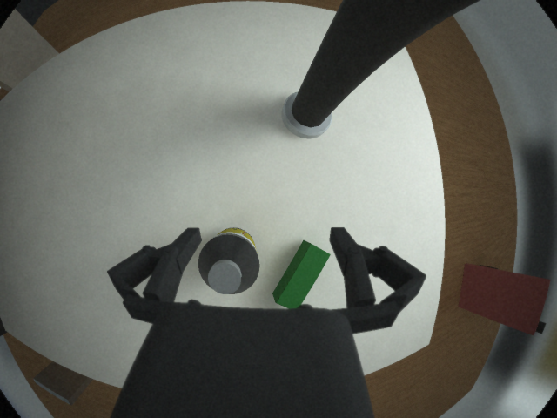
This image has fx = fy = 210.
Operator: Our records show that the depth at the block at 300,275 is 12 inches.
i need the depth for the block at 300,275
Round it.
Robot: 12 inches
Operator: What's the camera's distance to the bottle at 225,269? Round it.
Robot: 7 inches
